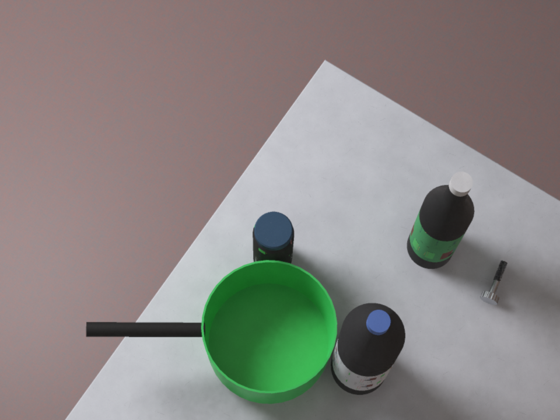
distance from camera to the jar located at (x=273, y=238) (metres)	1.65
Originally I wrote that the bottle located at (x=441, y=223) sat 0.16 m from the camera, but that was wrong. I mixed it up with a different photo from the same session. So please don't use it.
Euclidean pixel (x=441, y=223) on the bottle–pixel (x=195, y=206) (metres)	1.09
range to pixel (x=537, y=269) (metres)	1.8
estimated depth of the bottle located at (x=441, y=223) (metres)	1.61
